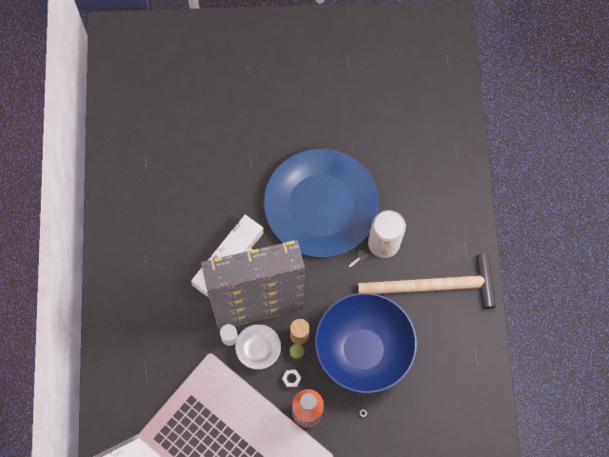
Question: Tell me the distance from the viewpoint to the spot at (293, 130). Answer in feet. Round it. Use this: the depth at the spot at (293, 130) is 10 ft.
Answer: 10 ft

